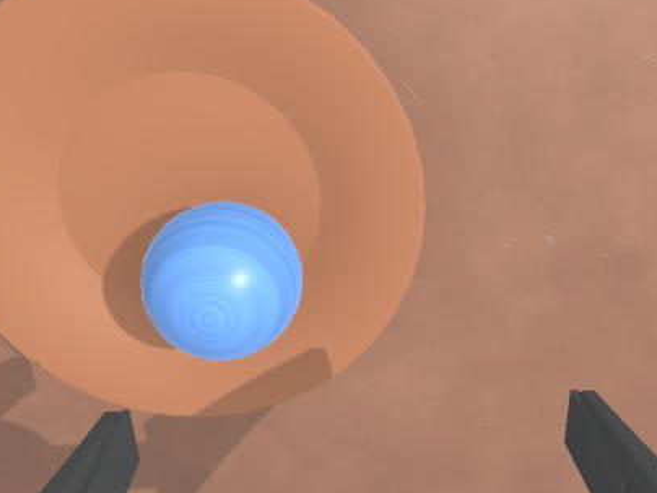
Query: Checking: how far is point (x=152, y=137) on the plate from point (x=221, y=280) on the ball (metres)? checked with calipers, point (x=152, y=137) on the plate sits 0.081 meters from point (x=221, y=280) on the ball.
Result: 0.081 meters
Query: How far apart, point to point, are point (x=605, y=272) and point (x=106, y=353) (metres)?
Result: ~0.241 meters
